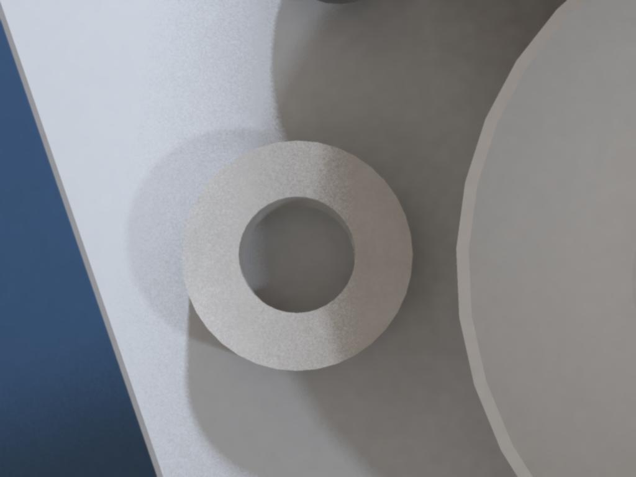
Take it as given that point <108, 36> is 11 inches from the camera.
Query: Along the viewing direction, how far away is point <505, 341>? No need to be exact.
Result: ~9 inches
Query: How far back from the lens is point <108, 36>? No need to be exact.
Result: 11 inches
